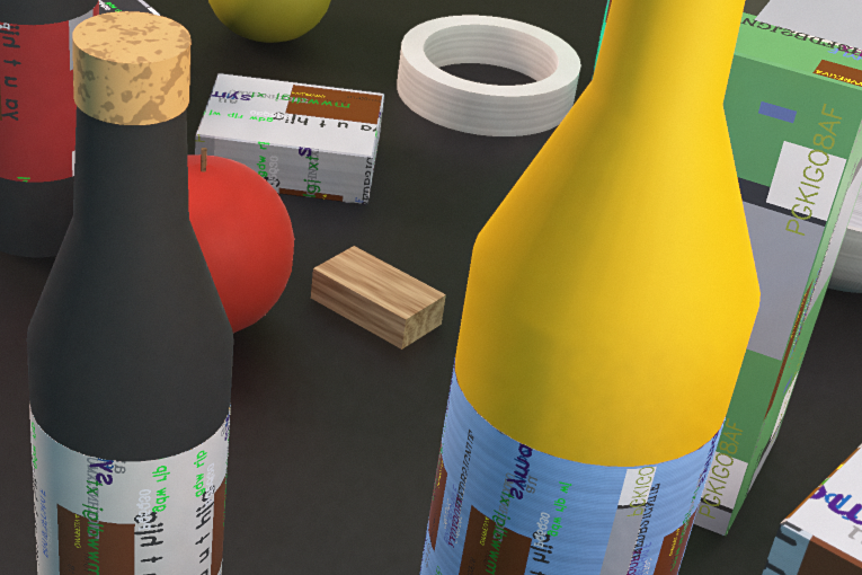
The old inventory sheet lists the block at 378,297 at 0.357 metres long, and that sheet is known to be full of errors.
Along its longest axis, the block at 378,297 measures 0.06 metres.
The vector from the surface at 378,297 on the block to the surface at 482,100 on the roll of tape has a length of 0.198 metres.
